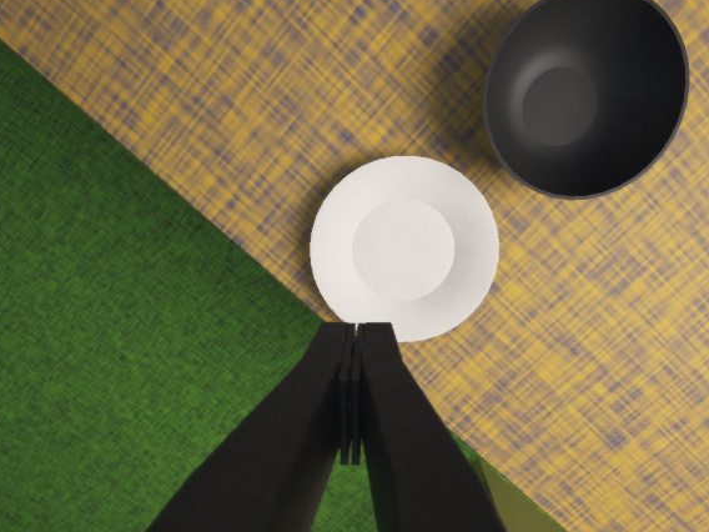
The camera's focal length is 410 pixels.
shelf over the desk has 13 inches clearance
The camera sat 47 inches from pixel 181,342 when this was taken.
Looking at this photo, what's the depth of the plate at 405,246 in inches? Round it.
16
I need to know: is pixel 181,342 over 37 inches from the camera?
yes
